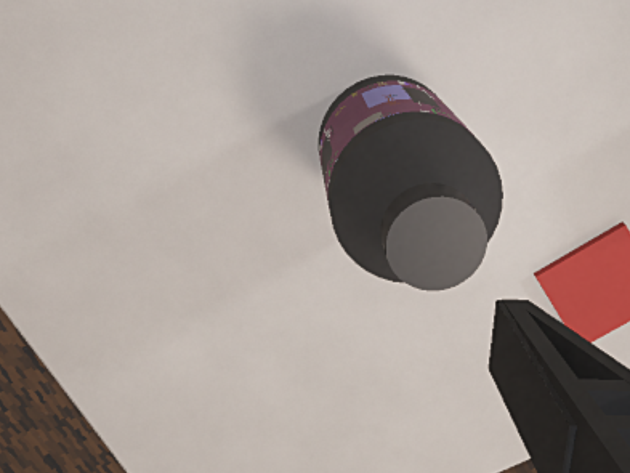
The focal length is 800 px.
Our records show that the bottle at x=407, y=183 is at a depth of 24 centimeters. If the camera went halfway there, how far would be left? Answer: 12 centimeters
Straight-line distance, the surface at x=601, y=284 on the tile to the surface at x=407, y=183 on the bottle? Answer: ~16.3 centimeters
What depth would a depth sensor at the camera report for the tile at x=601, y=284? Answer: ~36.2 centimeters
